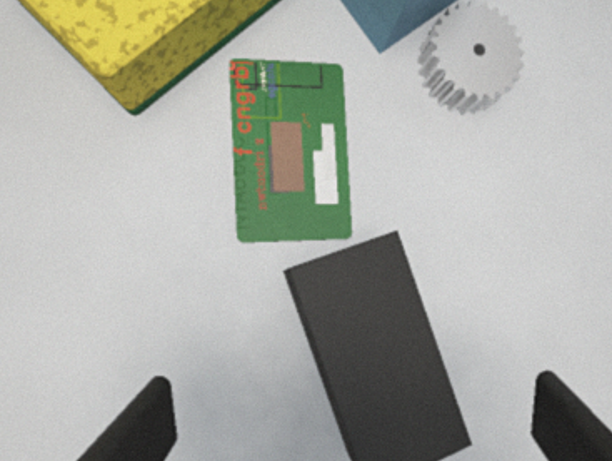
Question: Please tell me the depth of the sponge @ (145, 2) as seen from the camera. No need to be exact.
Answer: 17 centimeters

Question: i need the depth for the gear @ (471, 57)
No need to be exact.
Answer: 20 centimeters

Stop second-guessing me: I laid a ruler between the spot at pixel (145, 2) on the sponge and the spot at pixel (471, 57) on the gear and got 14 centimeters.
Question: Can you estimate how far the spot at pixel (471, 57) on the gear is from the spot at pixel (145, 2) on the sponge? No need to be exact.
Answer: 14 centimeters

